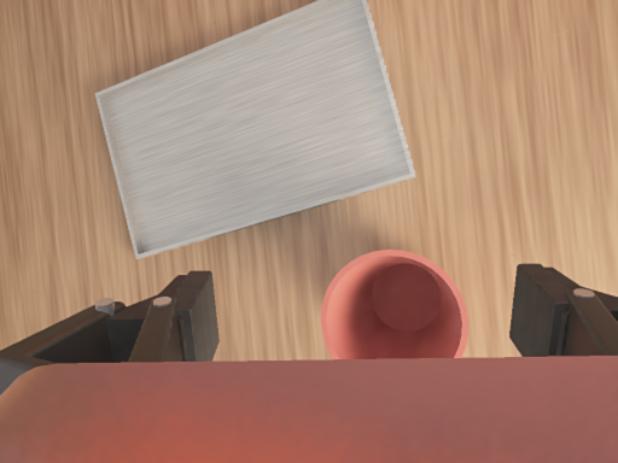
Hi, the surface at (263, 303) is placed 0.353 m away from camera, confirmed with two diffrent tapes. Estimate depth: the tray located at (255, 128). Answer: Depth: 0.348 m.
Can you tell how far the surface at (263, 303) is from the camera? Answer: No need to estimate: it's 0.353 m.
